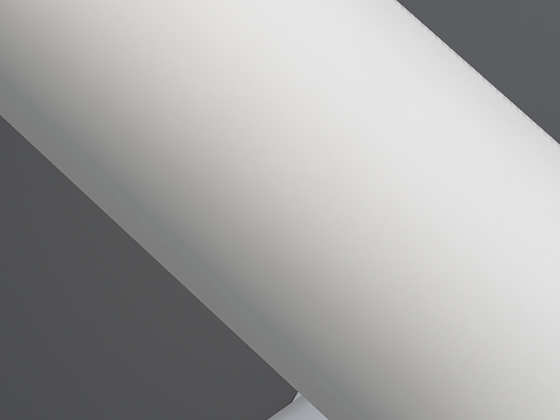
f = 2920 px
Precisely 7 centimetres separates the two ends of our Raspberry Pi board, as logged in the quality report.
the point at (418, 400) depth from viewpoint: 63 centimetres.
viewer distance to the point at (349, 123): 64 centimetres.
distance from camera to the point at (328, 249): 63 centimetres.
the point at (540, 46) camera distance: 117 centimetres.
